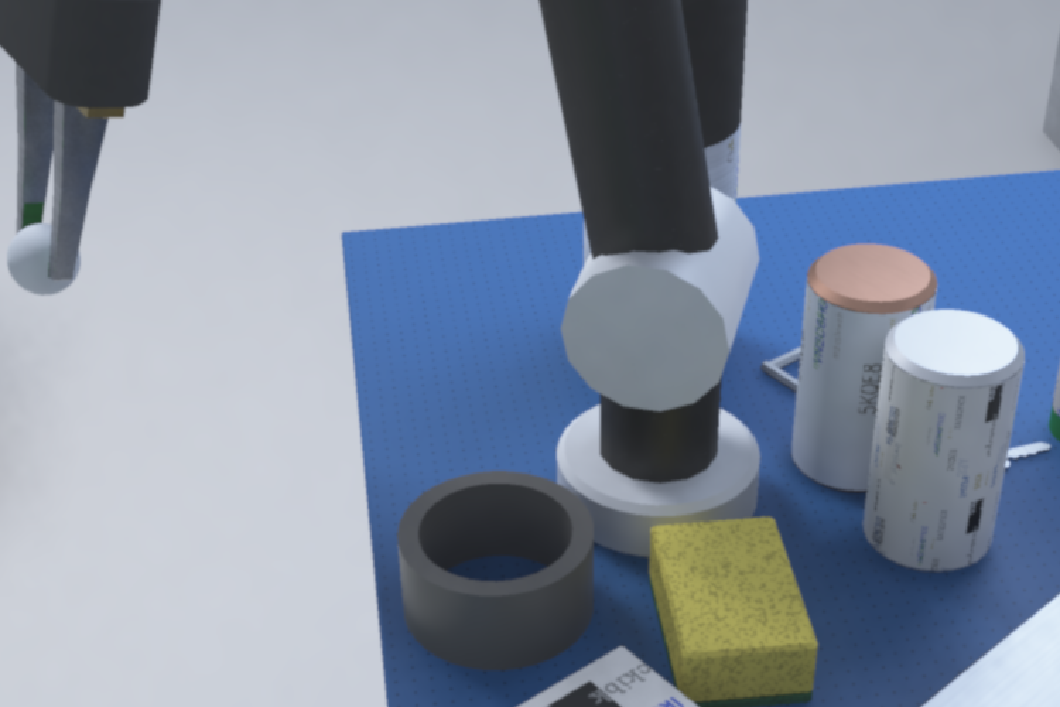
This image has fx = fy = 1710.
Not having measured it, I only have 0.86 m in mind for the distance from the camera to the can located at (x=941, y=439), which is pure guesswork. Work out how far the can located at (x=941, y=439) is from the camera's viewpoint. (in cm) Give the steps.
Real size ≈ 13.3 cm
Opposite edges: (927, 572), (959, 311)
Size in pixels = √((959 - 927)² + (572 - 311)²) = 263 px
Depth = focal length · real size / size in pixels = 1710 · 13.3 / 263 = 86.5 cm
